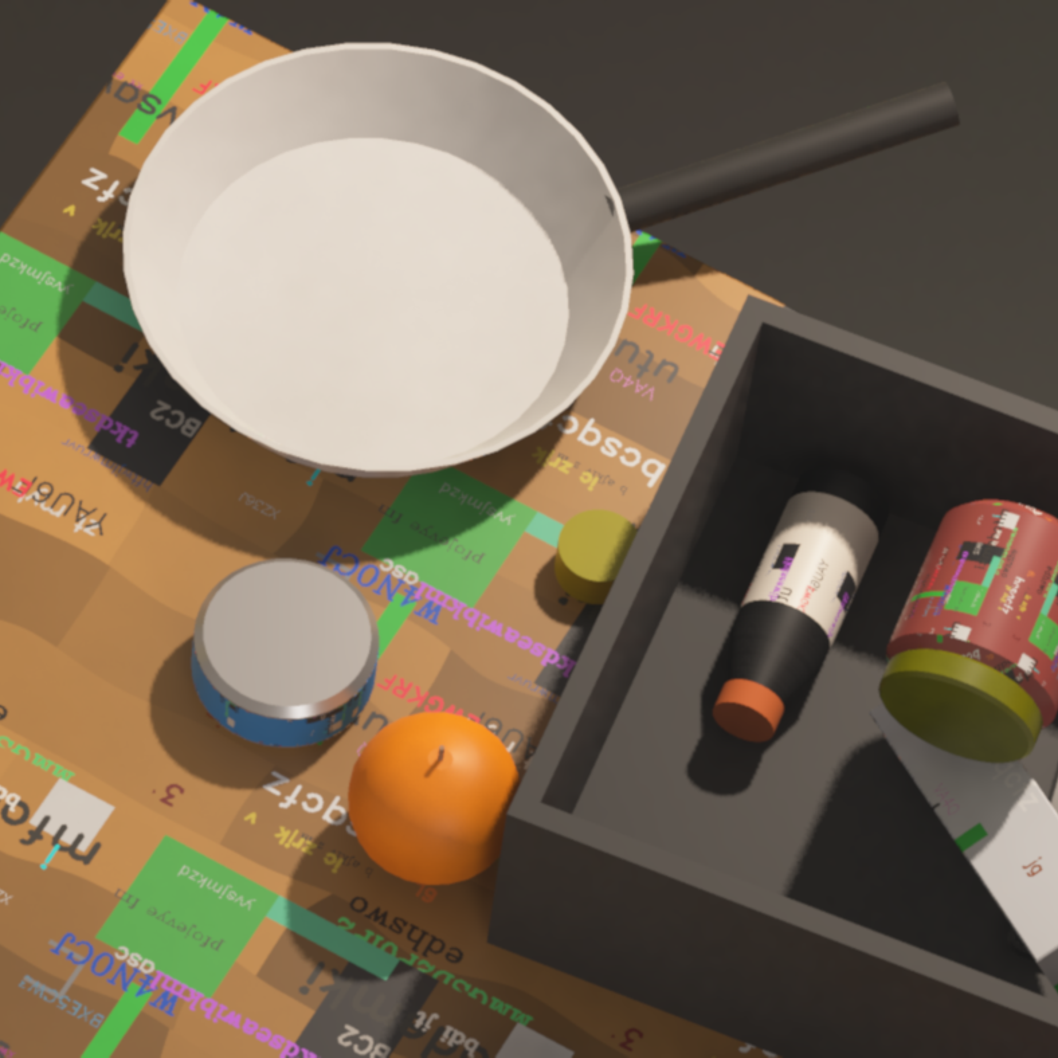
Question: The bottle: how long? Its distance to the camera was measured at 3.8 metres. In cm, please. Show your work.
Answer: Depth = 380.0 cm (your figure)
Endpoints: (736, 736), (853, 475)
Size in pixels = sqrt((853 - 736)^2 + (736 - 475)^2) = 286 px
Focal length: about 8110 px
True size = depth * size in pixels / focal length = 380.0 * 286 / 8110 = 13.4 cm
